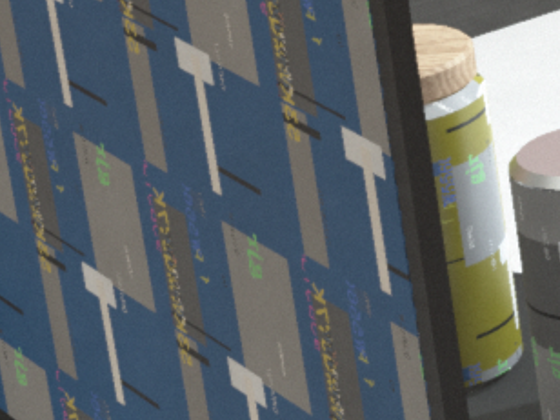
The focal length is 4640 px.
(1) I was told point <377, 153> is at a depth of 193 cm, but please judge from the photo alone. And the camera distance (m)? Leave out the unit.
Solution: 1.35
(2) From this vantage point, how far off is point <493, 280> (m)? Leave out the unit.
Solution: 1.99
